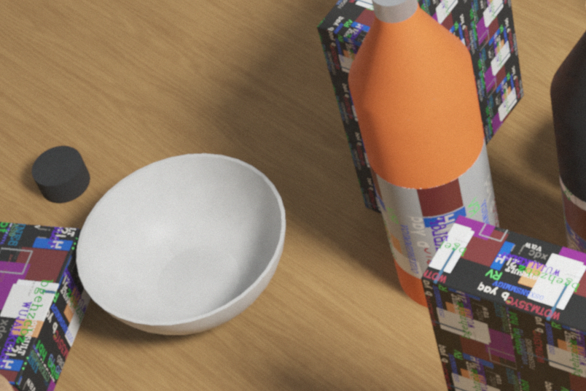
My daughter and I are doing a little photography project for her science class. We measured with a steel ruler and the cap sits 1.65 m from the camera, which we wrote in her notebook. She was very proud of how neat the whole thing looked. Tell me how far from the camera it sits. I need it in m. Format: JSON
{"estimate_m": 1.65}

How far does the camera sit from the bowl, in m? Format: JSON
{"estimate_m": 1.59}

